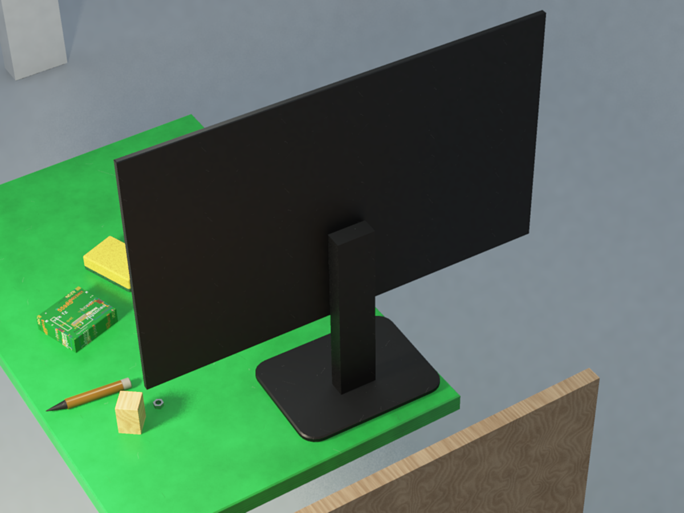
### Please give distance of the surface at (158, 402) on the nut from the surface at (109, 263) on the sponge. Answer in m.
0.28

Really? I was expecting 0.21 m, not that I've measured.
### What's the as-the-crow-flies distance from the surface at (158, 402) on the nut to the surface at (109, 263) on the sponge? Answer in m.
0.28

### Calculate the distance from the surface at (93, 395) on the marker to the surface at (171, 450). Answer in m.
0.15

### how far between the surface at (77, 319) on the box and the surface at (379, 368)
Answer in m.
0.44

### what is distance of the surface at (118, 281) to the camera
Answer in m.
2.42

